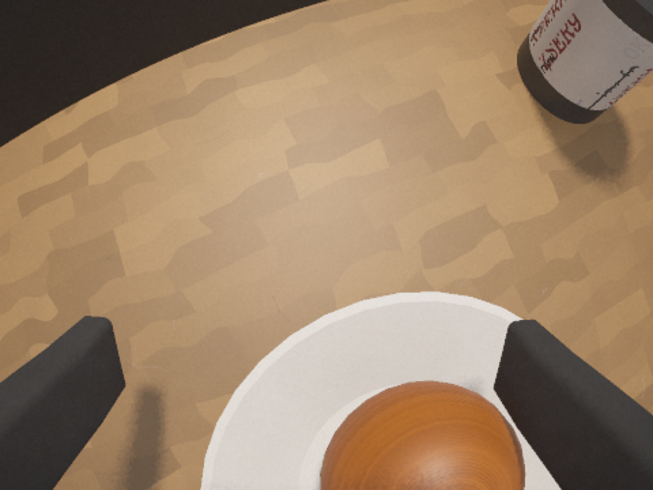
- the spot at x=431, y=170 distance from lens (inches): 6.5
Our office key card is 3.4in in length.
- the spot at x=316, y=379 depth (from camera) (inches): 5.2
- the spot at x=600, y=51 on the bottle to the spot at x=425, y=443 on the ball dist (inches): 6
